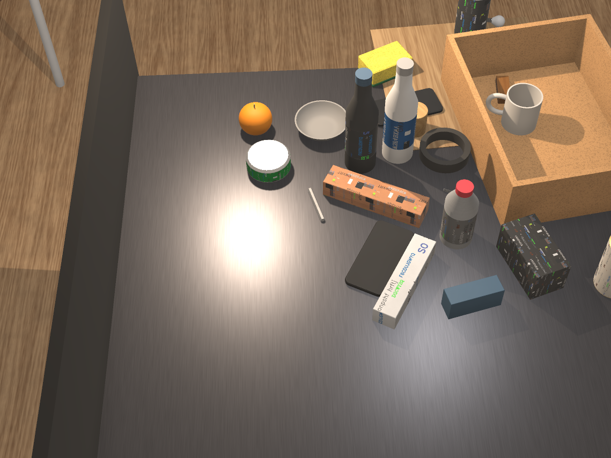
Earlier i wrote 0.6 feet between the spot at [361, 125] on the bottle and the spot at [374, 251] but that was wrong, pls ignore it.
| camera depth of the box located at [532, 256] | 5.1 feet |
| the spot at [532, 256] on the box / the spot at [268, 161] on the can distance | 1.7 feet |
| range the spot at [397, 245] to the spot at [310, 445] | 1.3 feet |
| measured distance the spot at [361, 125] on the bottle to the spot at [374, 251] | 0.7 feet |
